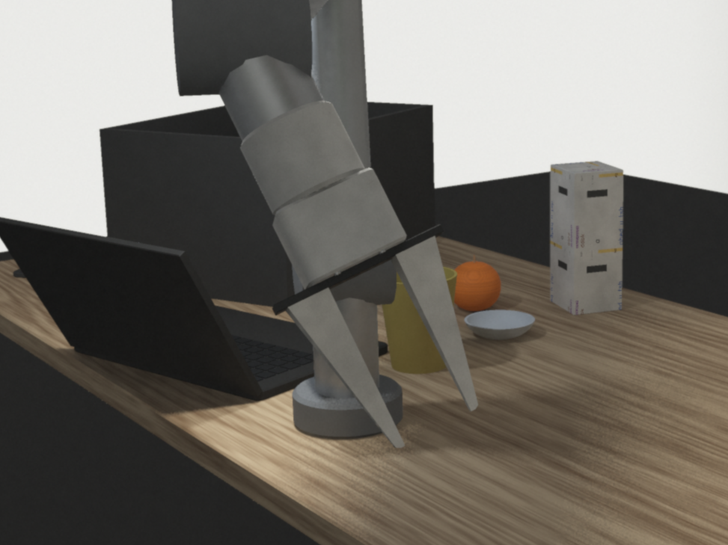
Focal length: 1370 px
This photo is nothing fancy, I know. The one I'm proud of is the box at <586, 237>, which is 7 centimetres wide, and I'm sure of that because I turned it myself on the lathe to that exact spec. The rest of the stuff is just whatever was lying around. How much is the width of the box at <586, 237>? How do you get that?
Actual size ≈ 7.0 cm (from the question)
Answer: 7.0 cm
